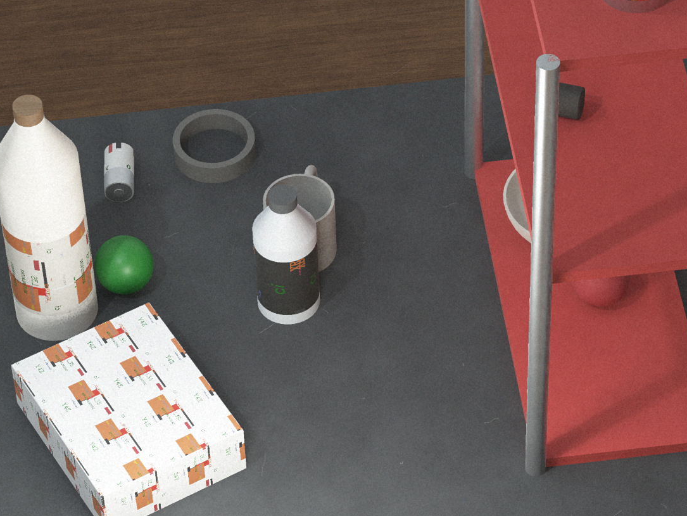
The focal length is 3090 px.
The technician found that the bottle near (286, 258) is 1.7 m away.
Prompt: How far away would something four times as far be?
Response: Going by the figure you gave, it's 6.8 m.

